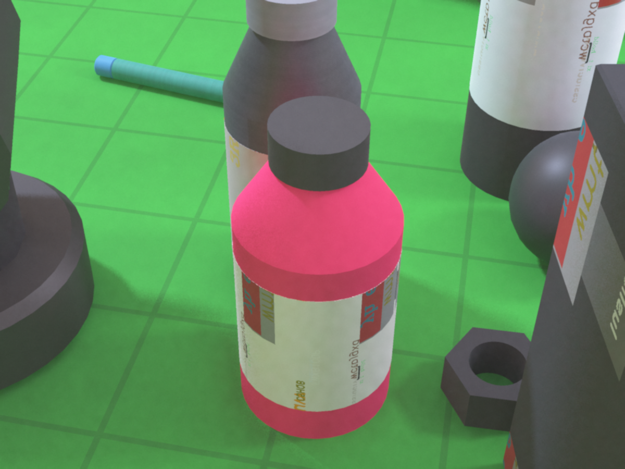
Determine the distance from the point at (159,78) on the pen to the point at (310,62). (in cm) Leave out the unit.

19.7

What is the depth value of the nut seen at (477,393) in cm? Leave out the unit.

32

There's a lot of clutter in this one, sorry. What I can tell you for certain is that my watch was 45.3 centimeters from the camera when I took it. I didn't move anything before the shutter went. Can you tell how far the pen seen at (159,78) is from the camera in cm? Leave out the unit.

48.7

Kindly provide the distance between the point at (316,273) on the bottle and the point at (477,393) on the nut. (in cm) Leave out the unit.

8.3

